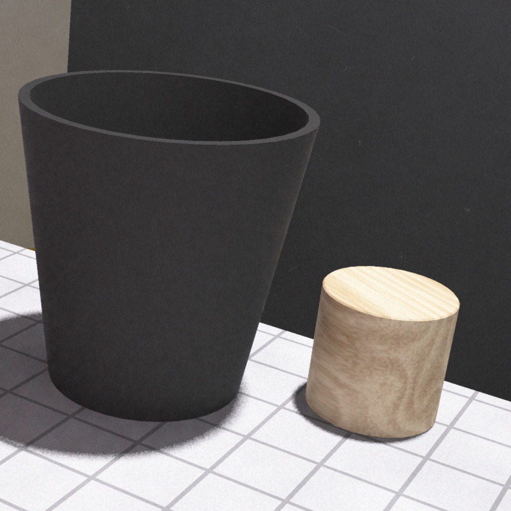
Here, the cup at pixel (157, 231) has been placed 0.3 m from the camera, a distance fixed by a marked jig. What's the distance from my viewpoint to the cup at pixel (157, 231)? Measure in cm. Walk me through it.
Depth = 30.0 cm (your figure)
No estimate is needed, so the answer is 30.0 cm.
